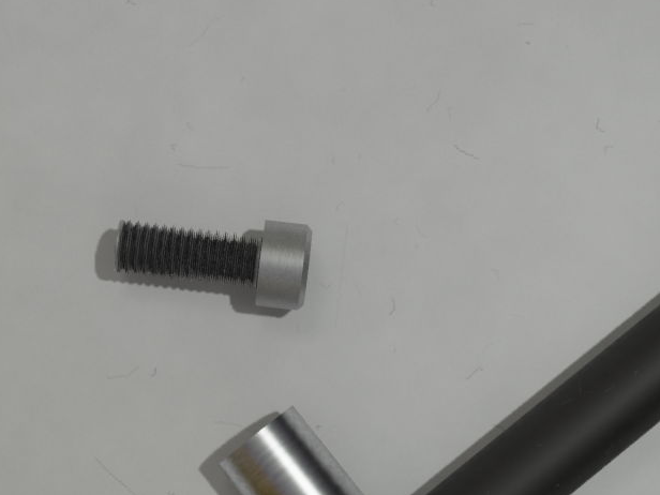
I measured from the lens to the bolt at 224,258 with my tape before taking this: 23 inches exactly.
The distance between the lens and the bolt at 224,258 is 23 inches.
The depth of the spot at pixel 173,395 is 24 inches.
